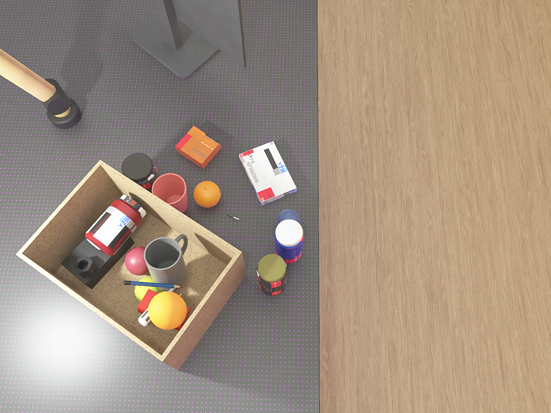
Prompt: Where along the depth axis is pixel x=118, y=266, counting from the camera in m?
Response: approximately 1.246 m

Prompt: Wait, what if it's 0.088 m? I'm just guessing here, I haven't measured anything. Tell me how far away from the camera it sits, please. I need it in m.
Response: approximately 1.246 m

